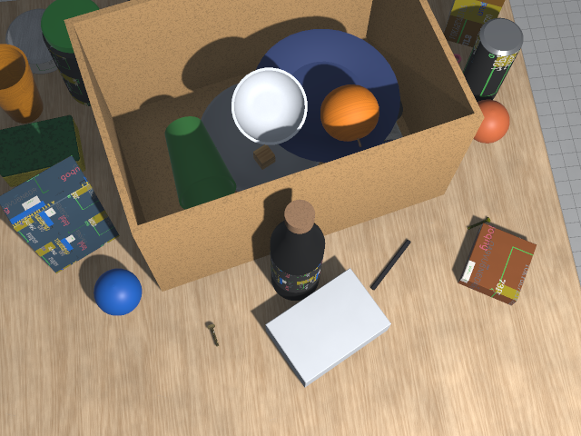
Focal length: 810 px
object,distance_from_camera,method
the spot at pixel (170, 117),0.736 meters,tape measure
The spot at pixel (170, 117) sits 0.736 meters from the camera.
